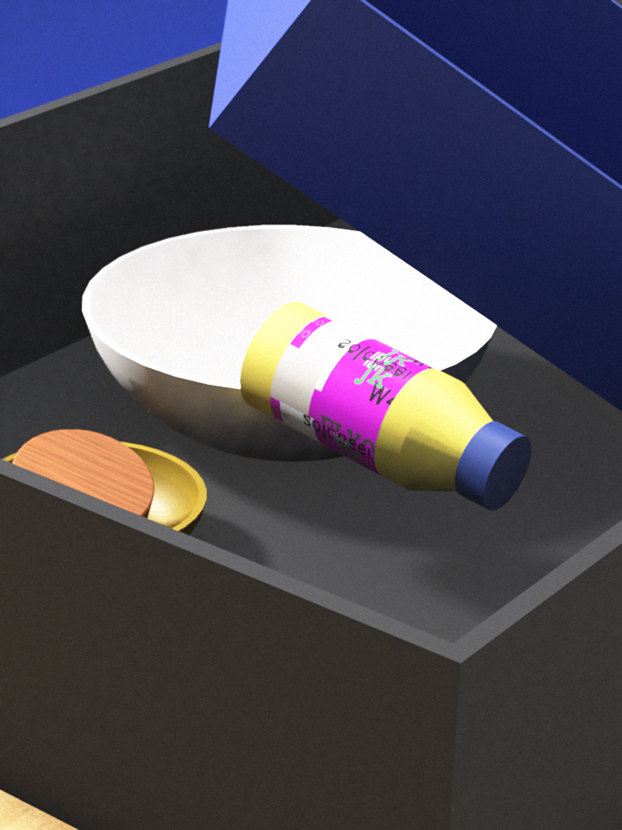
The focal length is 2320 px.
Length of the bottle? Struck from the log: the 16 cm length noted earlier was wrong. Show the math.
Depth ≈ 86.5 cm
Edge pixels: (251, 340), (521, 480)
Size in the image = √((521 − 251)² + (480 − 340)²) = 304 px
Actual size = depth × size in the image / focal length = 86.5 × 304 / 2320 = 11.3 cm
